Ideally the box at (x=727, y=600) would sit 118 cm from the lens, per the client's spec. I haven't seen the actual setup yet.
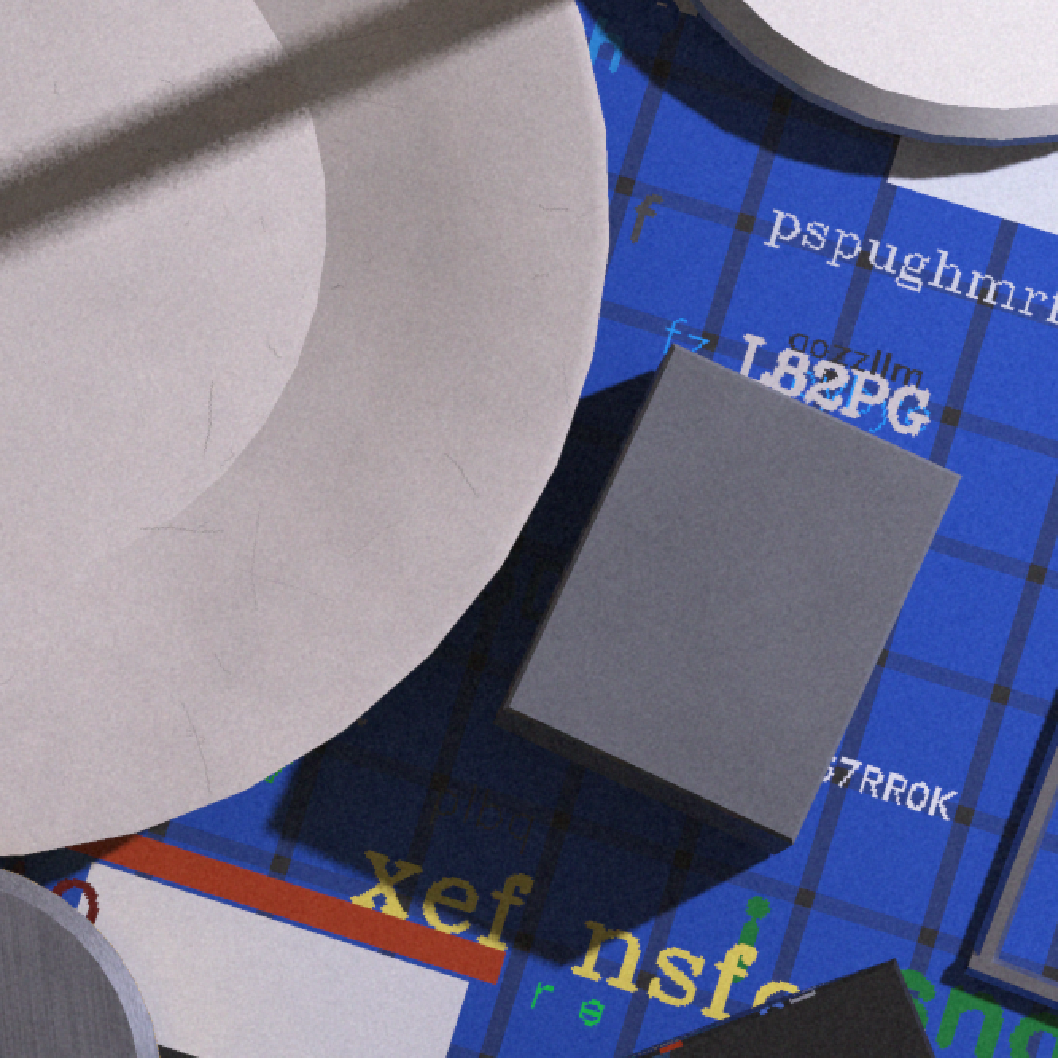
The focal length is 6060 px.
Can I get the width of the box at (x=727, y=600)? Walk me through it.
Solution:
Depth ≈ 111.3 cm
Opposite edges: (581, 533), (873, 668)
Span in the image = √((873 − 581)² + (668 − 533)²) = 322 px
True span = depth × span in the image ÷ focal length = 111.3 × 322 ÷ 6060 = 5.9 cm
